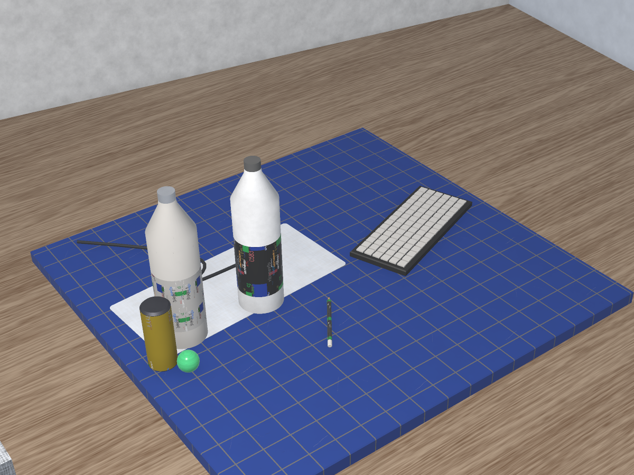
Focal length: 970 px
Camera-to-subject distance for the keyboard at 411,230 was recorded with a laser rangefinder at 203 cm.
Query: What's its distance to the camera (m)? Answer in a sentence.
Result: It's 2.03 m away.
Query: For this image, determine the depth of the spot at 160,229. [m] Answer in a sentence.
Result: The camera is 1.63 m from the spot at 160,229.
